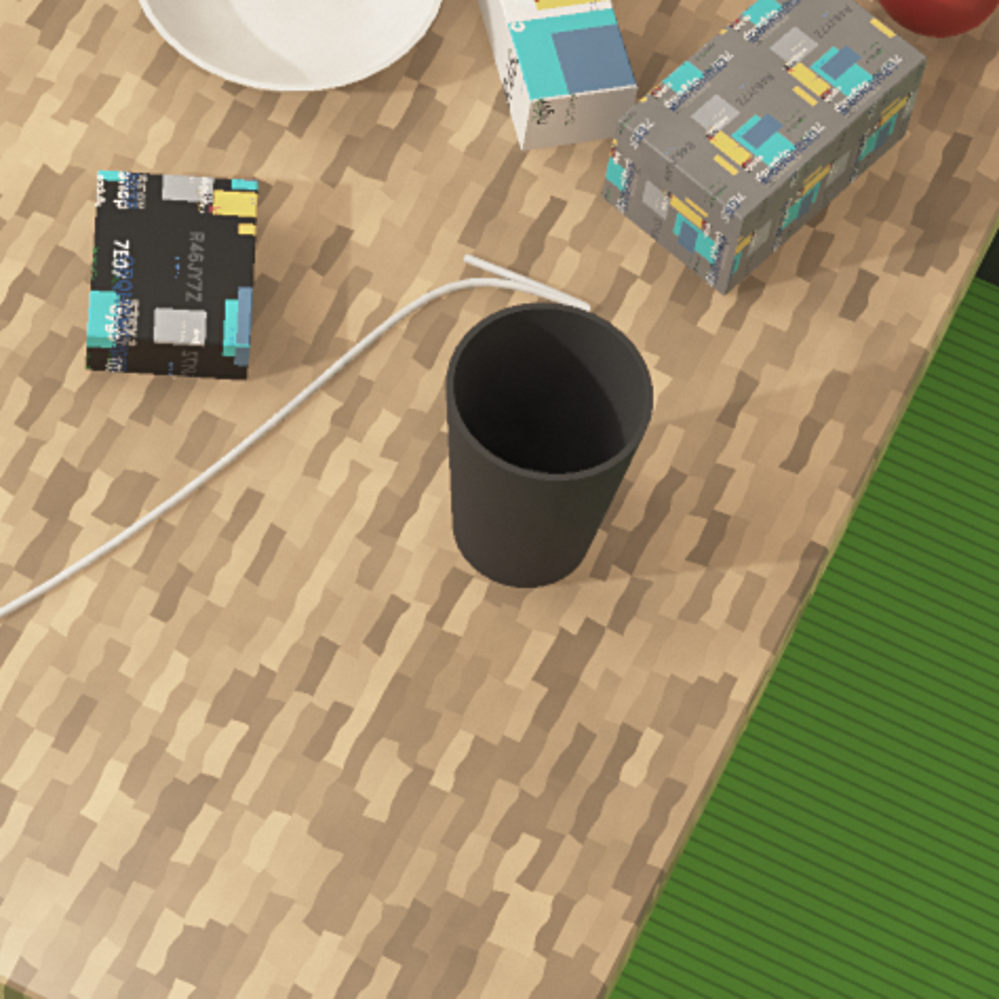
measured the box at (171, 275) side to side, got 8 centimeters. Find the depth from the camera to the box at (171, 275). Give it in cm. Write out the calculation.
Actual size ~ 8.0 cm, as given
Edges: (91, 269), (251, 280)
Size in the image = sqrt((251 - 91)**2 + (280 - 269)**2) = 160 px
Focal length ~ 5090 px
Depth = focal length * actual size / size in the image = 5090 * 8.0 / 160 = 254.5 cm
